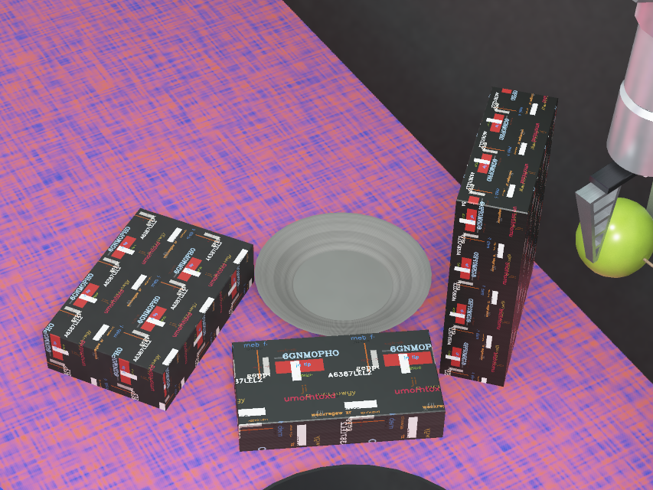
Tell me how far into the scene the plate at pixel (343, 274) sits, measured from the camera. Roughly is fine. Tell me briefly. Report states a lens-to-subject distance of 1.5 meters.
From what you told me, 1.5 meters.
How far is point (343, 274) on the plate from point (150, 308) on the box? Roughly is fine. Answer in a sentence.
It comes to 0.2 meters.
